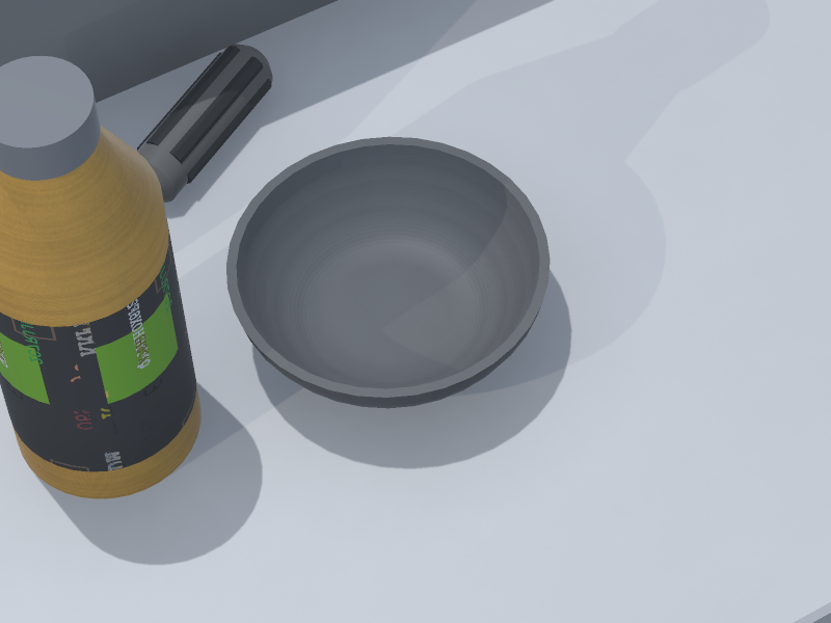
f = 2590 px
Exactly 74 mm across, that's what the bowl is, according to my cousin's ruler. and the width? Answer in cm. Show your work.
Real size: about 7.4 cm (your figure)
So the width is 7.4 cm.
